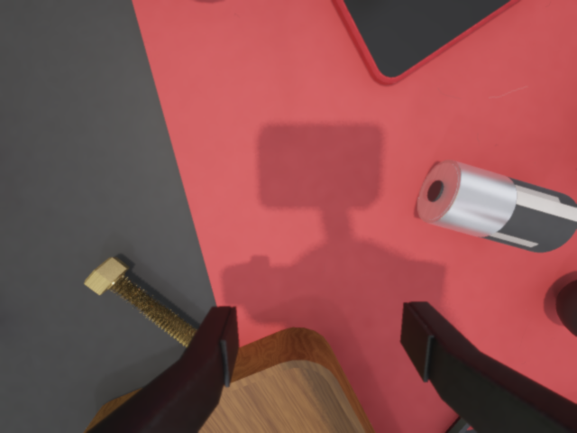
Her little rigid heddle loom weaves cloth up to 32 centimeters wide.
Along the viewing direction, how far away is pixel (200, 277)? 17 centimeters
